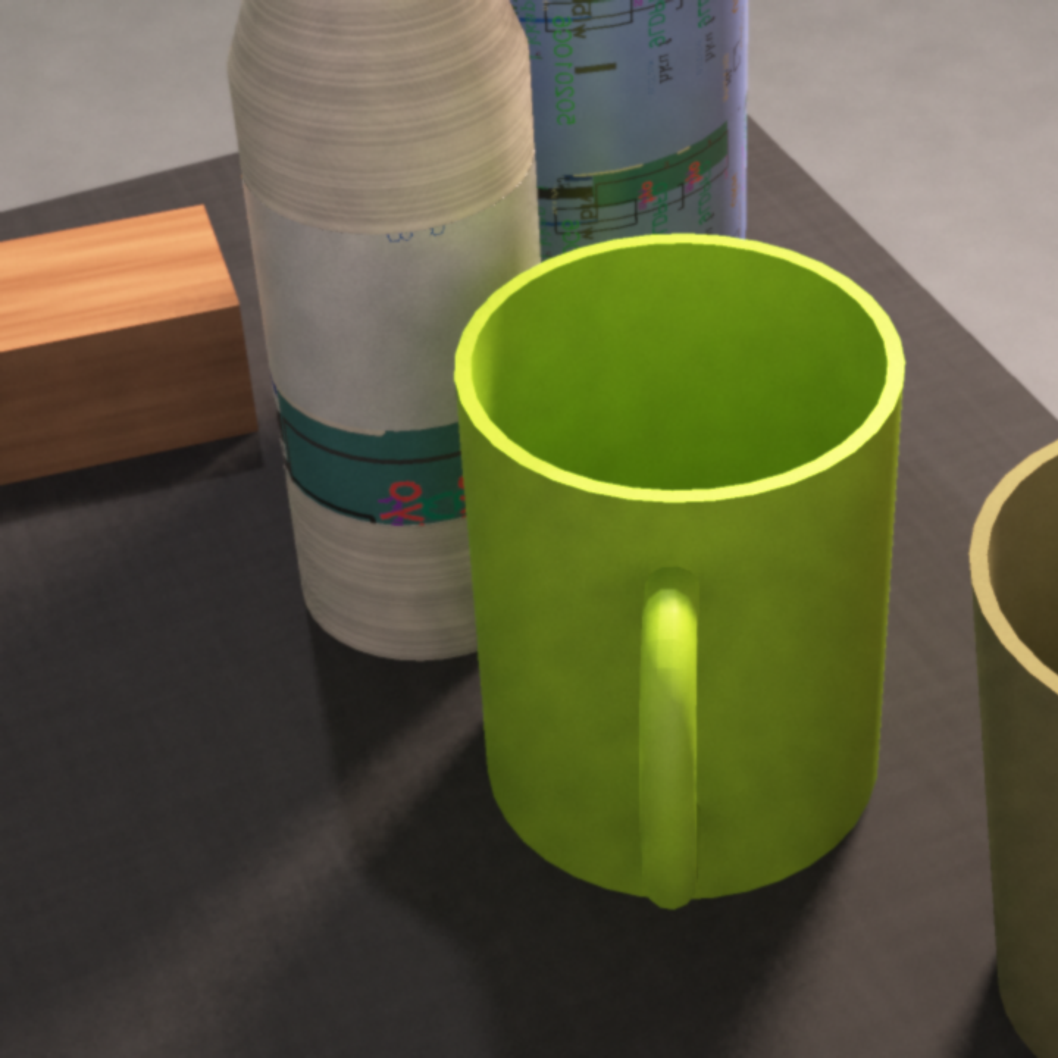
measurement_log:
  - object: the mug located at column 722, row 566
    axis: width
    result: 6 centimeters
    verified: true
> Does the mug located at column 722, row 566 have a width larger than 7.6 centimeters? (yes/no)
no
